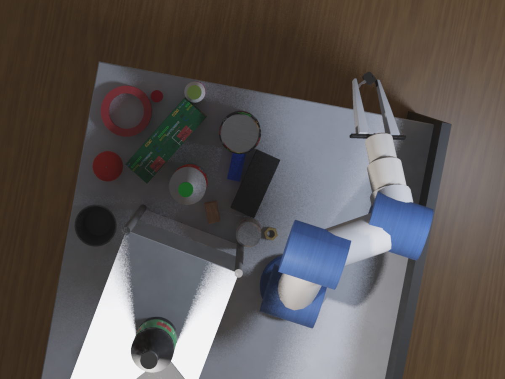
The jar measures 0.09 m across.
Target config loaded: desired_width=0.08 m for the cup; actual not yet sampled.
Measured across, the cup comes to 0.09 m.
